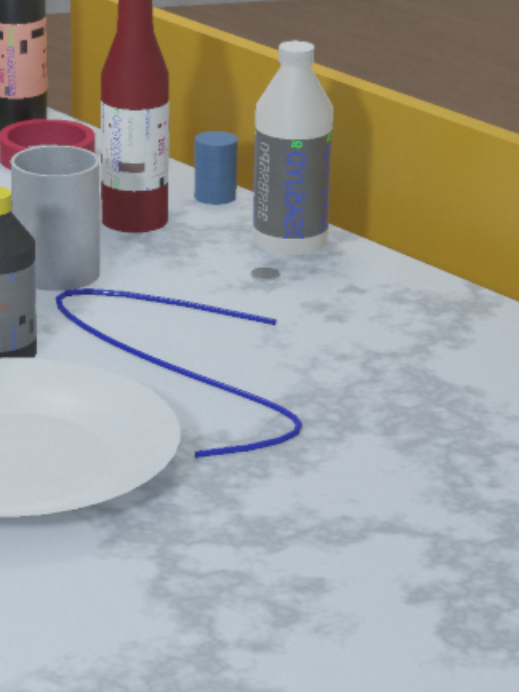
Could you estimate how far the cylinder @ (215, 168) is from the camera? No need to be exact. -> ~2.1 metres
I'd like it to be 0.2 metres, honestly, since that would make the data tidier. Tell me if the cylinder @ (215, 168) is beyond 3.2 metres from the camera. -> No
